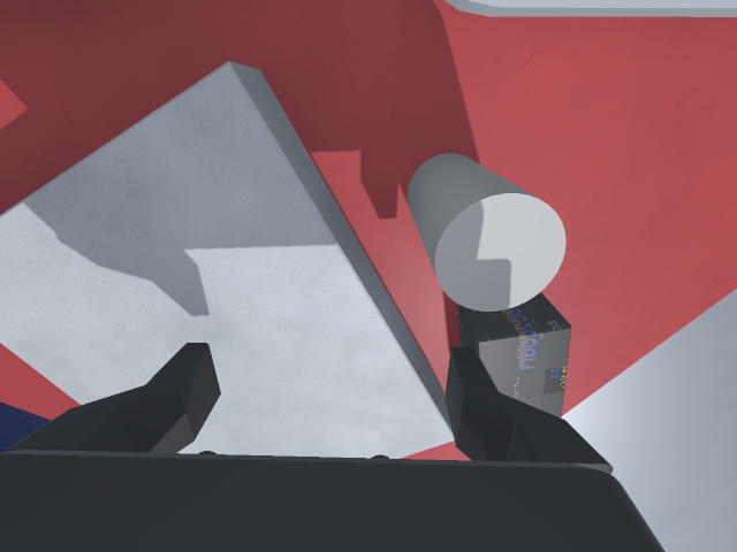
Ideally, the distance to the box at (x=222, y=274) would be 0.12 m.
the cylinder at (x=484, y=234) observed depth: 0.09 m
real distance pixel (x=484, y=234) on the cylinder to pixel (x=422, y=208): 0.03 m
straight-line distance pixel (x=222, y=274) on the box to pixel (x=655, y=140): 0.18 m
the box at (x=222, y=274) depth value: 0.13 m
